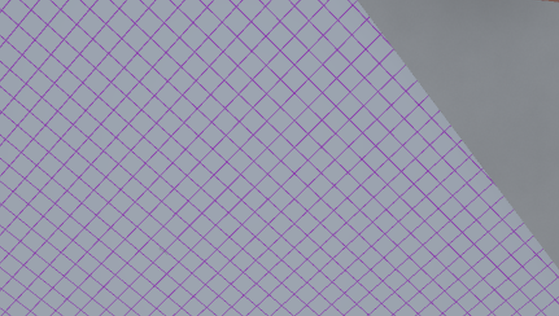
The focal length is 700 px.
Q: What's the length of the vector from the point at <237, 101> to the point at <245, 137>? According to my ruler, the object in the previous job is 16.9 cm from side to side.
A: 1.6 cm
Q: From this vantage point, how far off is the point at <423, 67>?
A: 30 cm
